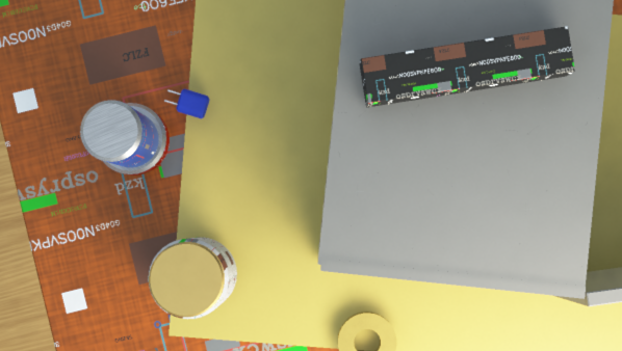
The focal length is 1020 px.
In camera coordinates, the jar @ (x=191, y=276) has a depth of 1094 millimetres.
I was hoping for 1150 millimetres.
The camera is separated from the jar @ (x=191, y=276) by 1094 millimetres.
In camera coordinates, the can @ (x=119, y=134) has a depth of 1086 millimetres.
